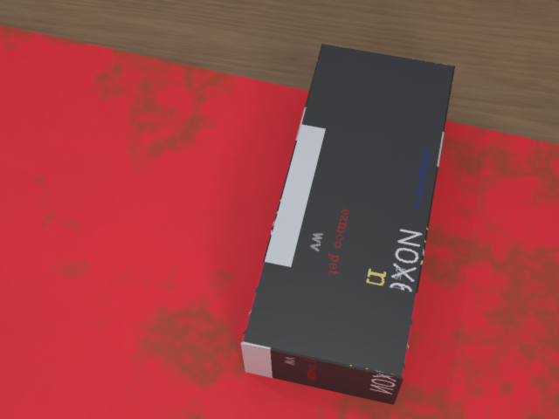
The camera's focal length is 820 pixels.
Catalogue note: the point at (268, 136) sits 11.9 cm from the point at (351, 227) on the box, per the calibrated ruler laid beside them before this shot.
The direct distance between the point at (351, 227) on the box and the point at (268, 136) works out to 11.9 cm.
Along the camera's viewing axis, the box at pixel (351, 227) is 46.9 cm out.
